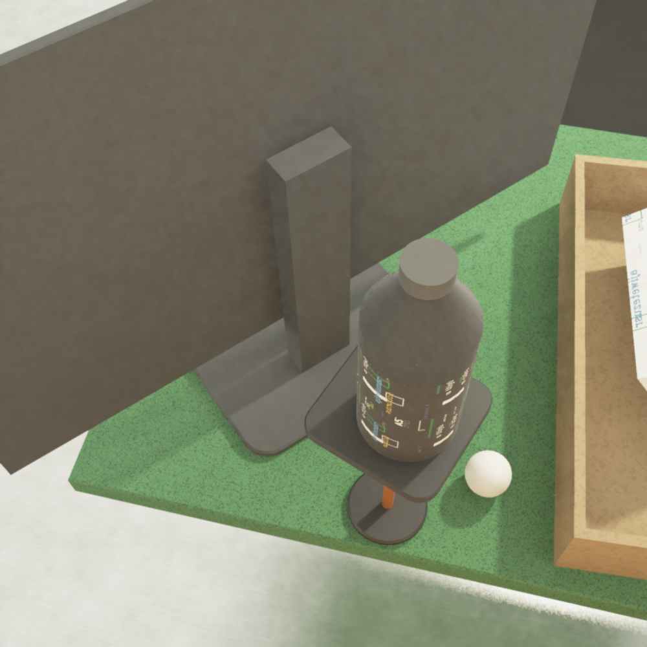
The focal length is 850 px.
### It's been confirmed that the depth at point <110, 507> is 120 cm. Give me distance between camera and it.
120 cm, as you mentioned.

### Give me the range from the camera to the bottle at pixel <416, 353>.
It's 34.2 cm away.

